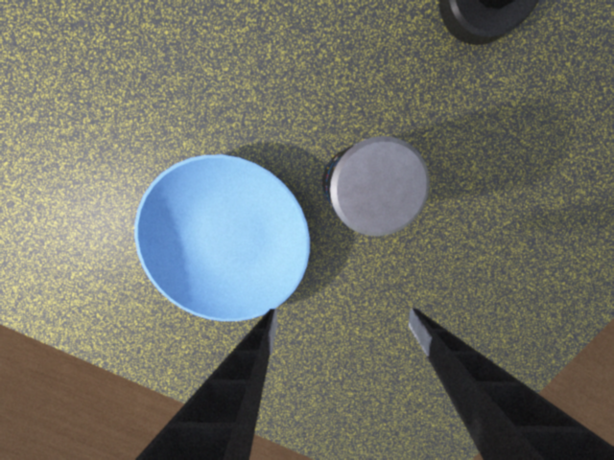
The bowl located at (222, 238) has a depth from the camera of 30 centimeters.
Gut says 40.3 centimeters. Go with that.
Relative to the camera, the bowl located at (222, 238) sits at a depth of 30 centimeters.
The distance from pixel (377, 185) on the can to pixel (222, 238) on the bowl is 20 centimeters.
